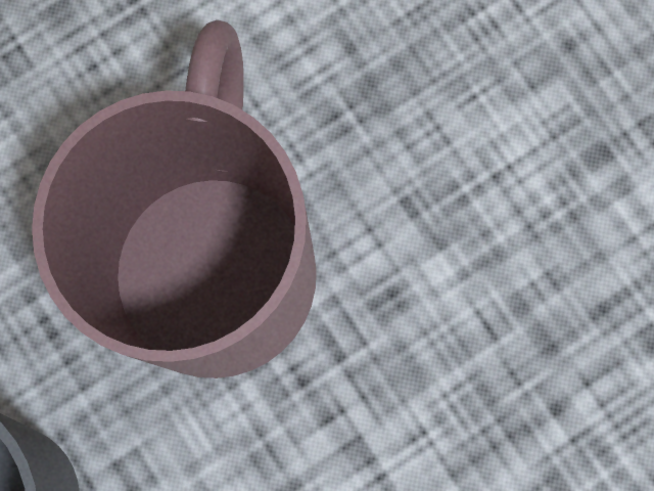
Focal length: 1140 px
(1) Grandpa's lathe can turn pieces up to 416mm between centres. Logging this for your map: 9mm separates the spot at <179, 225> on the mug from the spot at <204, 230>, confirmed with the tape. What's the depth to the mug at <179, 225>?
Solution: The camera is 391mm from the mug at <179, 225>.
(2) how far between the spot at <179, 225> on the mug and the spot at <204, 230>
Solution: It comes to 9mm.
